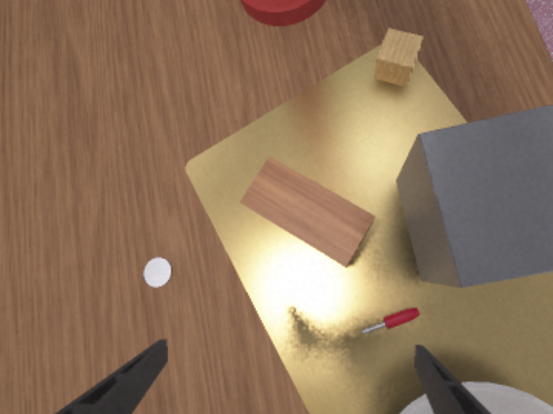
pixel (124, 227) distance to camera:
305 millimetres
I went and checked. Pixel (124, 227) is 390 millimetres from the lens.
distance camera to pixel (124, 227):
390 millimetres
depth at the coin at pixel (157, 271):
368 millimetres
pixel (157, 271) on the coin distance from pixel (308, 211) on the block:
182 millimetres
